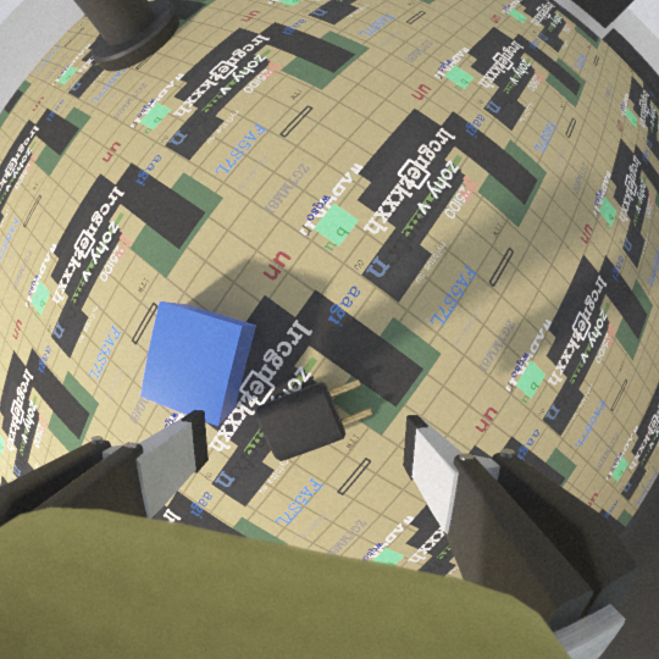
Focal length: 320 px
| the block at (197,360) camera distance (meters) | 0.158 |
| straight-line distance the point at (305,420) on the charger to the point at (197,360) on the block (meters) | 0.068 |
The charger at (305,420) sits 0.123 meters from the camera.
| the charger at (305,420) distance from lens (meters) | 0.123 |
